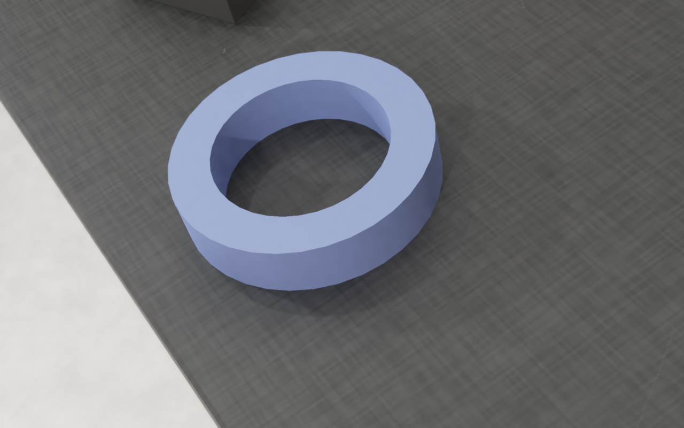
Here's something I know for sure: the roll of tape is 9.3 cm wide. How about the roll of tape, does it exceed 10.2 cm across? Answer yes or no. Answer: No.
